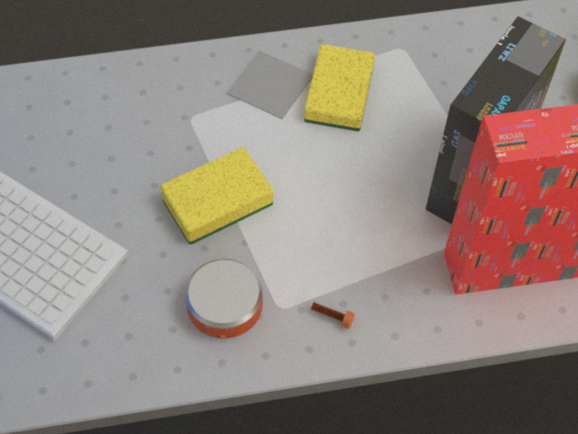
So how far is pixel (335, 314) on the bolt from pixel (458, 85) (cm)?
Approximately 37.3 cm.
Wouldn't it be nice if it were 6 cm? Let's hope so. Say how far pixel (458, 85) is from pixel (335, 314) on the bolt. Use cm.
~37.3 cm
